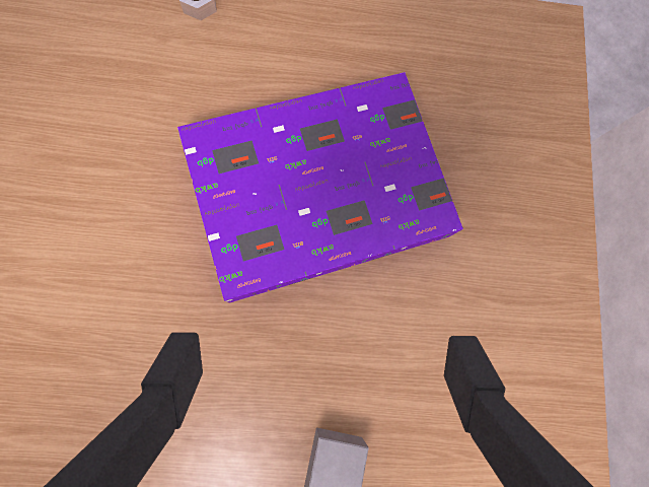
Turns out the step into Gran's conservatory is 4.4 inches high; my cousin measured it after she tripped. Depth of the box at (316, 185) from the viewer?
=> 14.3 inches from the camera.
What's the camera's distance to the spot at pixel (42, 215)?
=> I'd estimate 14.7 inches.
